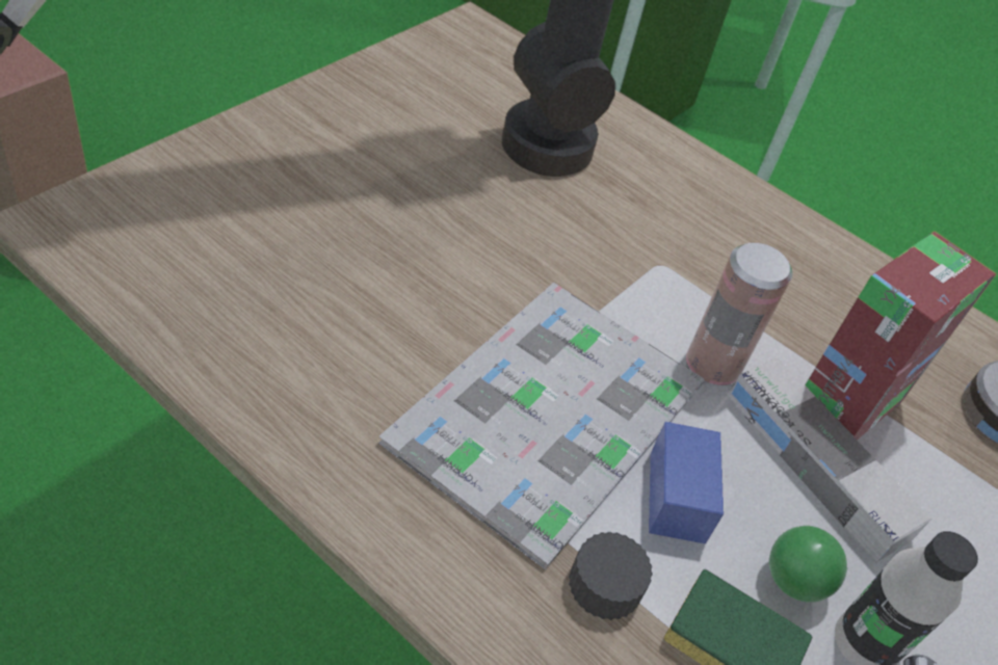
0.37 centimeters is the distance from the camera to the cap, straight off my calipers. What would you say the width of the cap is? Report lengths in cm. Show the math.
0.37 centimeters can't be right, so I'll go by the picture.
Distance from the camera ≈ 71.0 cm
Opposite edges: (575, 558), (645, 593)
Apparent size = sqrt((645 - 575)^2 + (593 - 558)^2) = 78 px
Focal length ≈ 980 px
Actual size = distance from the camera * apparent size / focal length = 71.0 * 78 / 980 = 5.7 cm
